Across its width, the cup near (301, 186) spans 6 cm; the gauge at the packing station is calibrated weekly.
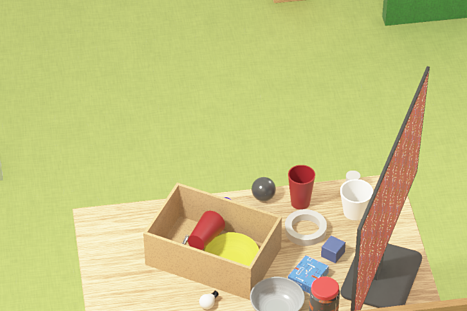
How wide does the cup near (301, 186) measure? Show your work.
Real size ≈ 6.0 cm (from the question)
No estimate is needed, so the answer is 6.0 cm.
